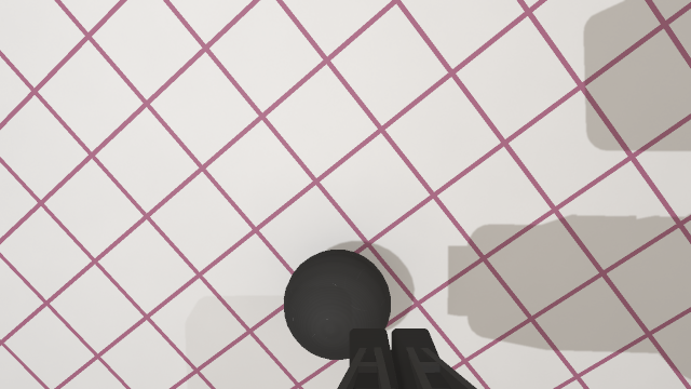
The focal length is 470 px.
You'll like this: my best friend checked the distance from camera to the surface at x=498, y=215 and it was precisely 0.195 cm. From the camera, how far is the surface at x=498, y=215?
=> That 0.195 cm doesn't fit this picture. I'd estimate 0.195 m.
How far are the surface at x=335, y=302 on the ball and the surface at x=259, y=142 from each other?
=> About 0.075 m, straight-line.
